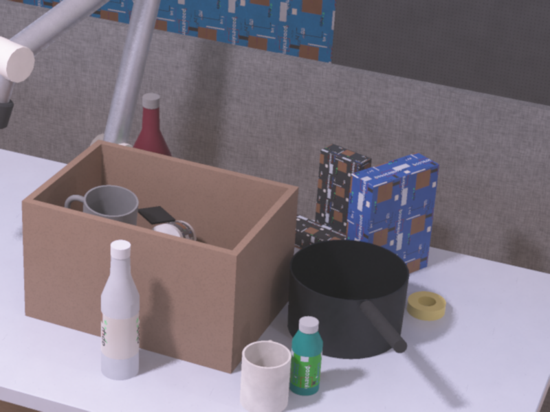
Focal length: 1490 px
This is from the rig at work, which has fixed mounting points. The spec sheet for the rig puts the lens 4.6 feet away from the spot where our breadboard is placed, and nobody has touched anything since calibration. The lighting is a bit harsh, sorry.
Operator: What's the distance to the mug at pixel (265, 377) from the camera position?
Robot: Estimated at 7.4 feet.
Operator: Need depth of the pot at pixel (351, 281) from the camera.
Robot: I'd say 8.5 feet.
